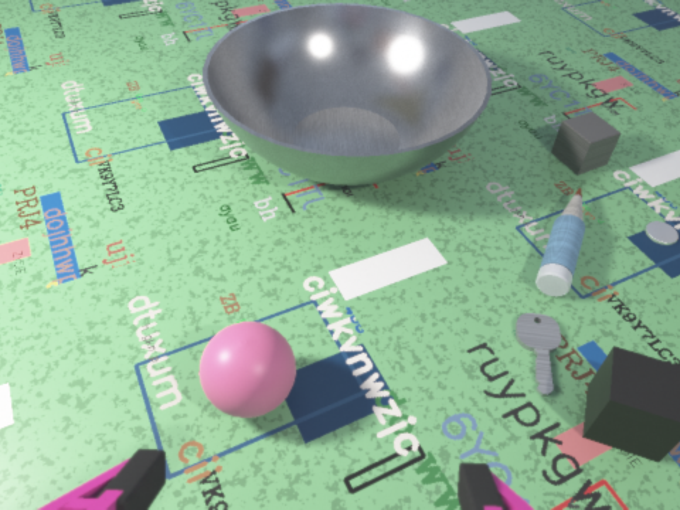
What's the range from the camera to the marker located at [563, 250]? Estimated at 325 mm.
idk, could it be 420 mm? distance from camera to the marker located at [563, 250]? Maybe 325 mm.
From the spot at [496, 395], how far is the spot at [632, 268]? About 129 mm apart.
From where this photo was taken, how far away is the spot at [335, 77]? Close to 447 mm.
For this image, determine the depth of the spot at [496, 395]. Roughly 283 mm from the viewpoint.
